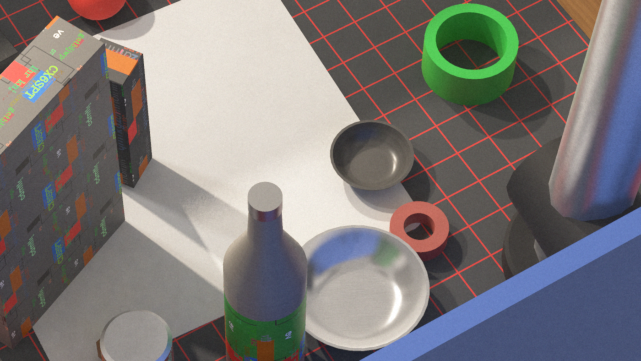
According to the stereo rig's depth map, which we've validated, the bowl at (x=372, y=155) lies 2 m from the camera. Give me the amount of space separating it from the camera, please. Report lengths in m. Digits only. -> 2
